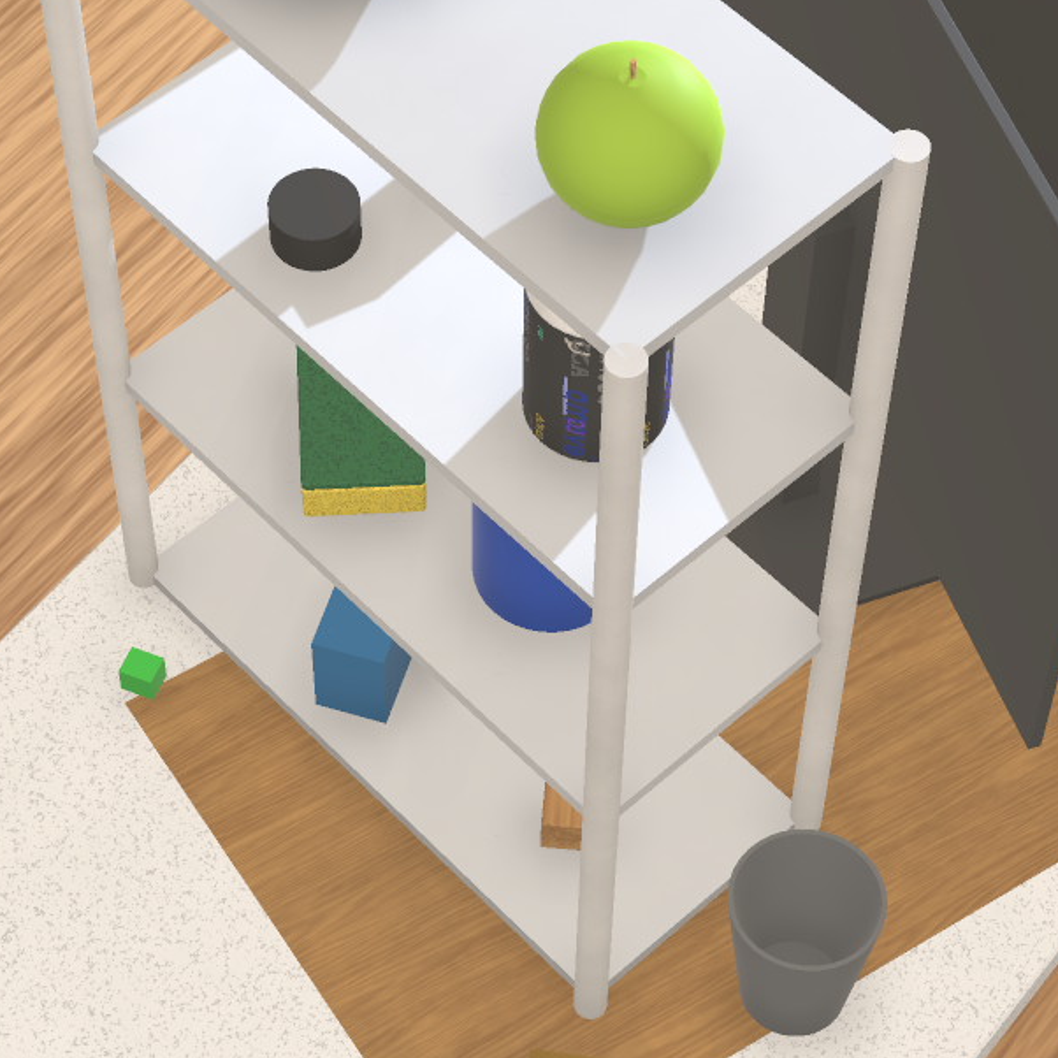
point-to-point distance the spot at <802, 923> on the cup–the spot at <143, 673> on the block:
0.43 meters.
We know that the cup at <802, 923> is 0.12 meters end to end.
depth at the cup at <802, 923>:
2.04 meters.
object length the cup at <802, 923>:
0.12 meters.
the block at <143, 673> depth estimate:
2.15 meters.
